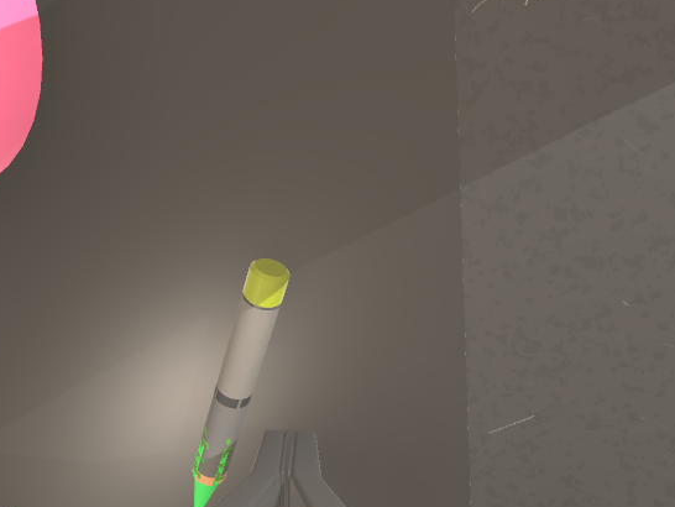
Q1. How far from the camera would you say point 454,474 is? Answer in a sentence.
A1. It's roughly 17 centimetres from the lens.

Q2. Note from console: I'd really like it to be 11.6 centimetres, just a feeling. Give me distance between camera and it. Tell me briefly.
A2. 17 centimetres, roughly.

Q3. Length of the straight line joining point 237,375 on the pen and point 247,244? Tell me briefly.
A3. About 3.5 centimetres apart.

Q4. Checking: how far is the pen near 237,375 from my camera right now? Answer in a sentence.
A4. The camera is 16.7 centimetres from the pen near 237,375.

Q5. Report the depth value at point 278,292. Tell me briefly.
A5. Somewhere near 15.7 centimetres.

